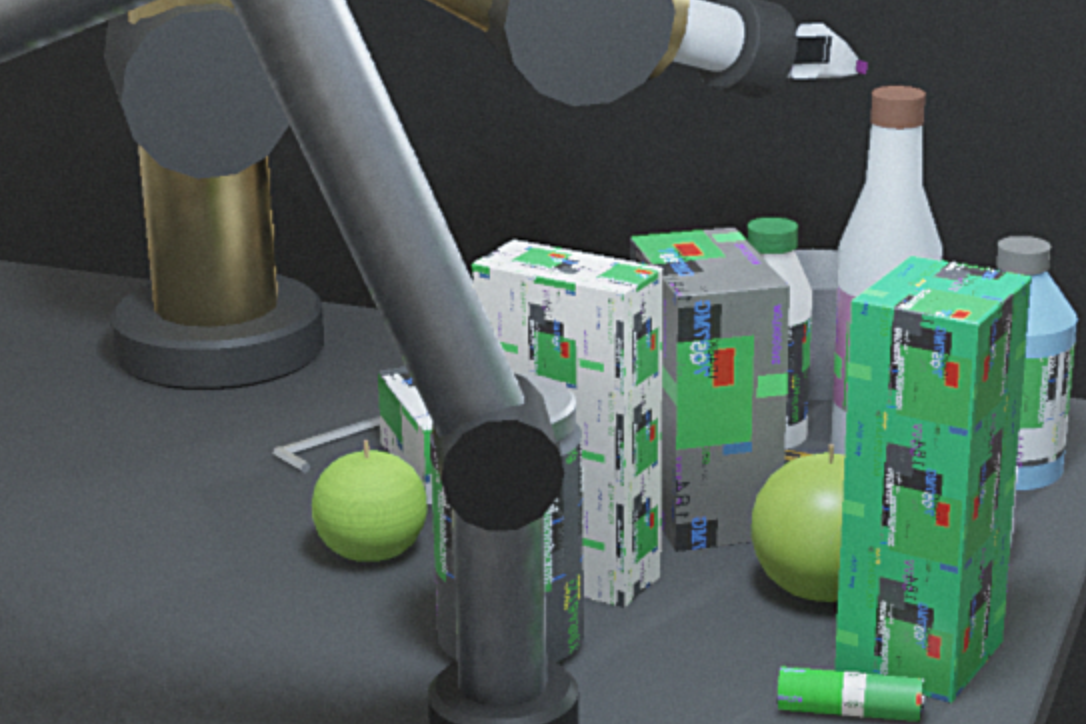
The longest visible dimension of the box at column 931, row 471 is 0.207 m.
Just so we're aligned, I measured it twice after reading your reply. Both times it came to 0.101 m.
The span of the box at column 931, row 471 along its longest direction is 0.101 m.
